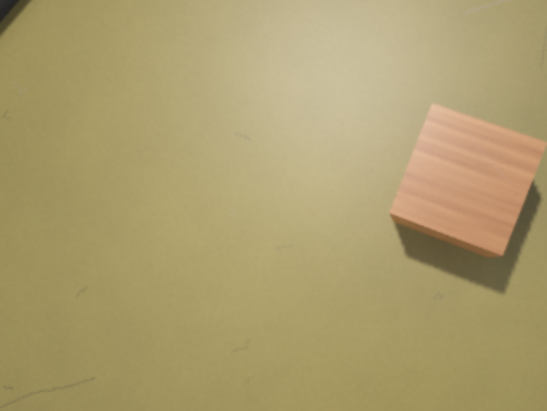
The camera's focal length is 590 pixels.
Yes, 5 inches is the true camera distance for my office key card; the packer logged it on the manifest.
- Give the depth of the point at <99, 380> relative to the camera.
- Depth: 6.3 inches.
